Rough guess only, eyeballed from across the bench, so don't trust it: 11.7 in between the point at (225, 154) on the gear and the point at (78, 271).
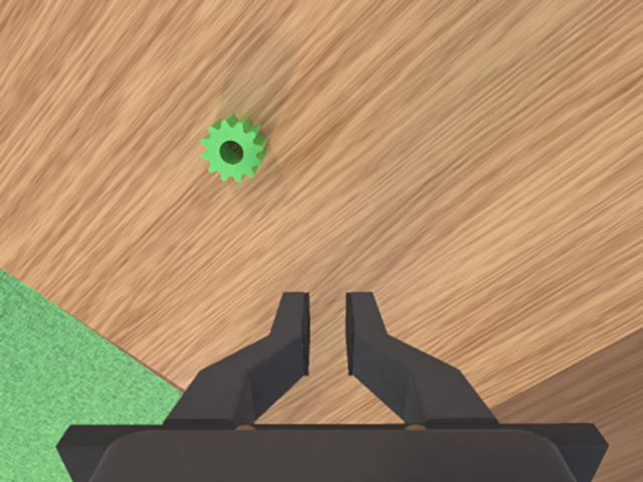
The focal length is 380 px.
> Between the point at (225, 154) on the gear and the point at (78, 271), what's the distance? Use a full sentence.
Measured point to point, the point at (225, 154) on the gear and the point at (78, 271) are 4.8 in apart.
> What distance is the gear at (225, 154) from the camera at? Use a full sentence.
The camera is separated from the gear at (225, 154) by 7.3 in.
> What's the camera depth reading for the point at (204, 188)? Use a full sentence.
The point at (204, 188) has a depth from the camera of 8 in.
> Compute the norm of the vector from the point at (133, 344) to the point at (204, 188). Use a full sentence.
Measured in 3D, the distance from the point at (133, 344) to the point at (204, 188) is 4.9 in.
